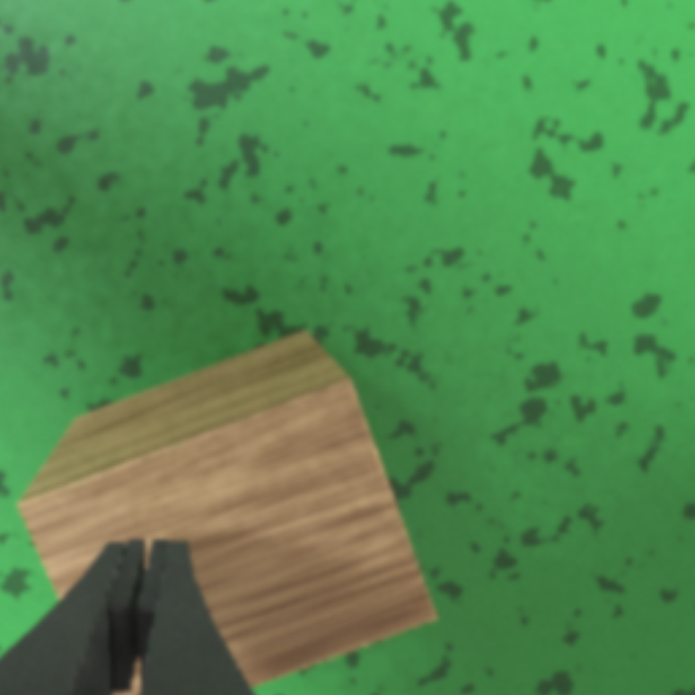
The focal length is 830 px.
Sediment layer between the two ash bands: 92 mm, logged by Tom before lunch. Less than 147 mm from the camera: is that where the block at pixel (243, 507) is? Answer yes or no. Yes.
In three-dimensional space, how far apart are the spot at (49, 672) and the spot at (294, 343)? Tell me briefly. approx 101 mm
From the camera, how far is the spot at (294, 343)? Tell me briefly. It's 164 mm away.
